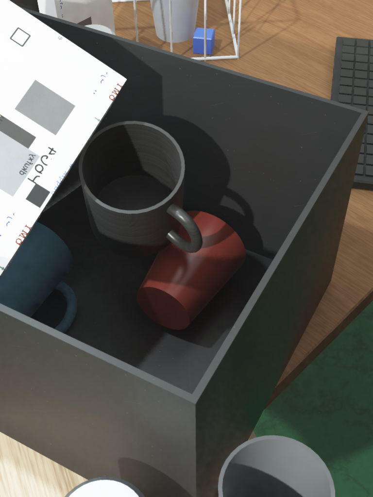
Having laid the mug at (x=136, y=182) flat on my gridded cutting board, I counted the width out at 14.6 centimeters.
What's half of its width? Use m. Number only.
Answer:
0.073
